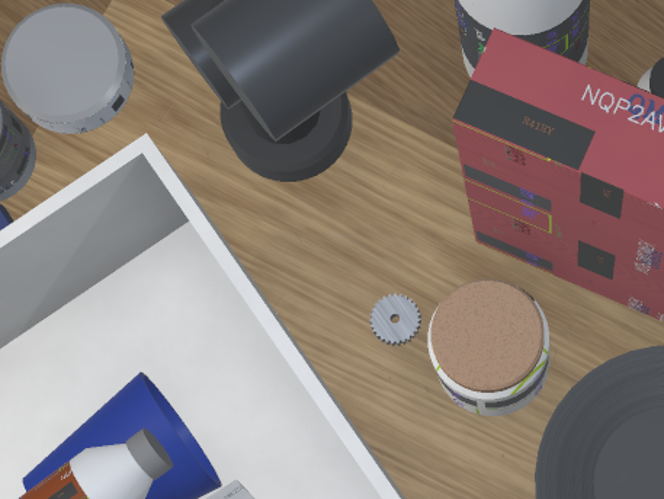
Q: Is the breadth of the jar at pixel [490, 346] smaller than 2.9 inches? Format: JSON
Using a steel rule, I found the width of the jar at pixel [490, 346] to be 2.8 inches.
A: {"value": true}
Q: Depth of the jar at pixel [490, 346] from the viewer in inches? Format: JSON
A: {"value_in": 45.5}
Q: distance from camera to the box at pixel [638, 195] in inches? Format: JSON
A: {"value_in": 38.7}
